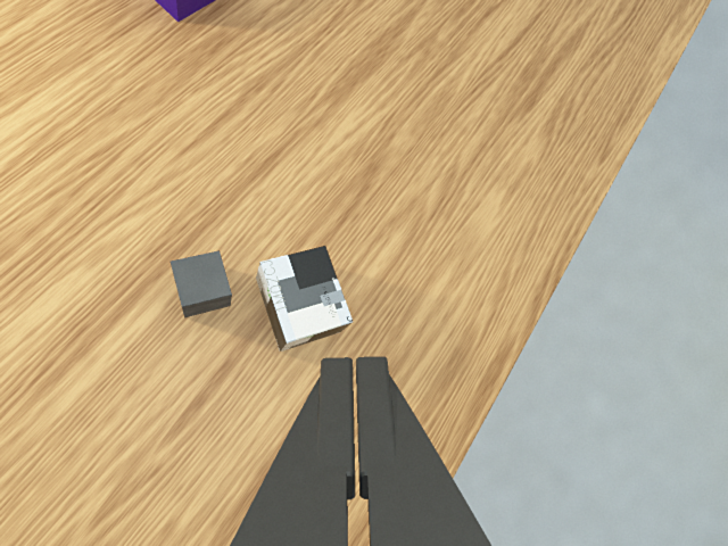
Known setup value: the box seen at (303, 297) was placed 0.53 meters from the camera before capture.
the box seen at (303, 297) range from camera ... 0.53 meters.
